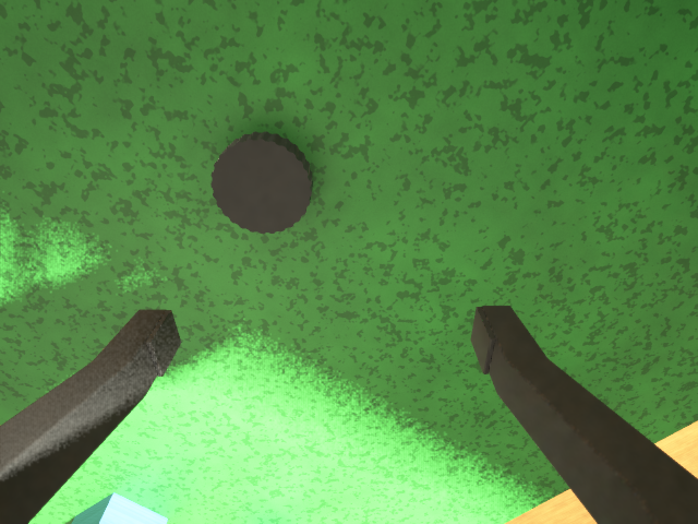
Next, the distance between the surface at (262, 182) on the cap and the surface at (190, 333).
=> 5.1in
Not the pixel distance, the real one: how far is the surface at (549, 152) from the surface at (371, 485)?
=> 12.6in
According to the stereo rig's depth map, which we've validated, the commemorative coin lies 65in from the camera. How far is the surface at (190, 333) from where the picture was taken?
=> 10.8in
